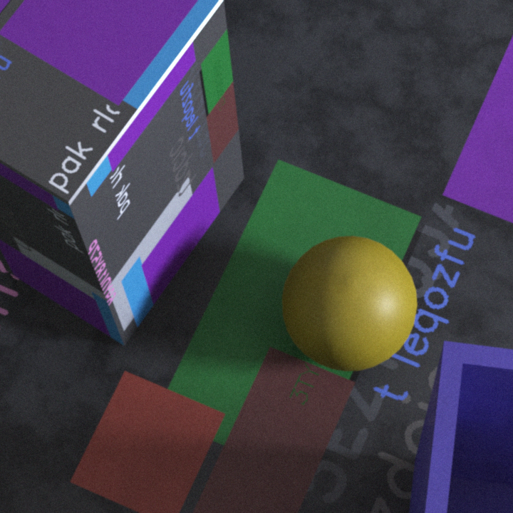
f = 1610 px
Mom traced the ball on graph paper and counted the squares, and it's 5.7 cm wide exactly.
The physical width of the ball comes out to 5.7 cm.
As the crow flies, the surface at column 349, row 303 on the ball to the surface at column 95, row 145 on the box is 14.8 cm.
